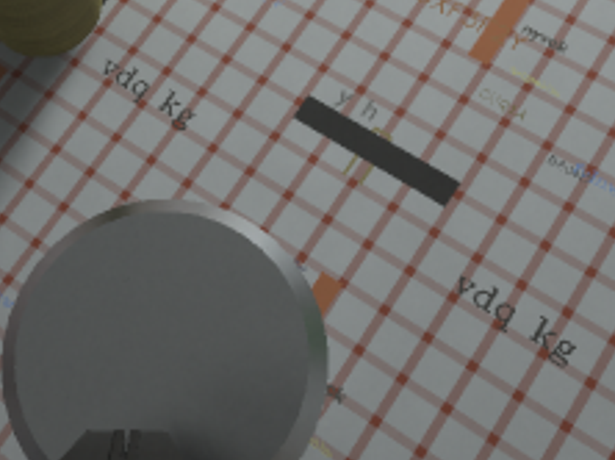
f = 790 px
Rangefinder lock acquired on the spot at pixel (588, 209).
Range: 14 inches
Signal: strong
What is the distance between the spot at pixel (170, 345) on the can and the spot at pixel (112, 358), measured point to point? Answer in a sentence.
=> The Euclidean distance from the spot at pixel (170, 345) on the can to the spot at pixel (112, 358) measures 0.6 inches.
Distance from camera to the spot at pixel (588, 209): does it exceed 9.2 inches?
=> yes
